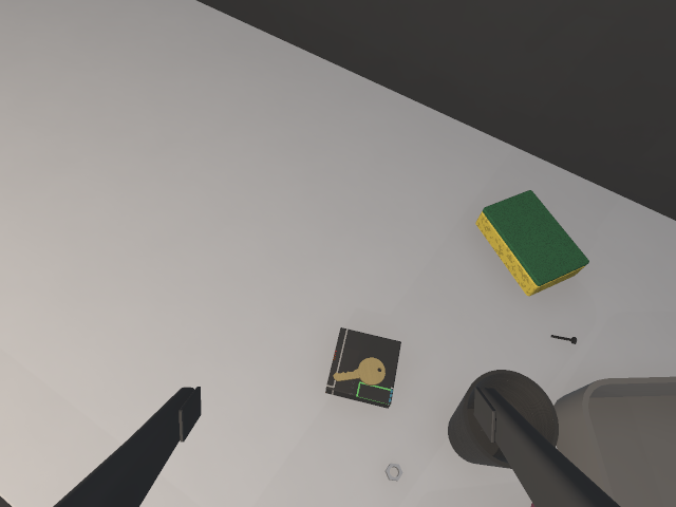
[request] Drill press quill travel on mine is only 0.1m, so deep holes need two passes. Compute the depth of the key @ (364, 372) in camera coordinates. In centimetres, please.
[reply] The camera is 41.7cm from the key @ (364, 372).
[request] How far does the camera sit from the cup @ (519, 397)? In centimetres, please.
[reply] It's about 37.5cm away.
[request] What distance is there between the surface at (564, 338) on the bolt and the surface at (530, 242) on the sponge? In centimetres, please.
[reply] I'd say 10.5cm.
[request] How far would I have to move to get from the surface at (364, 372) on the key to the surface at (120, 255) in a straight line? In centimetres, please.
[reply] Just about 29.2cm.
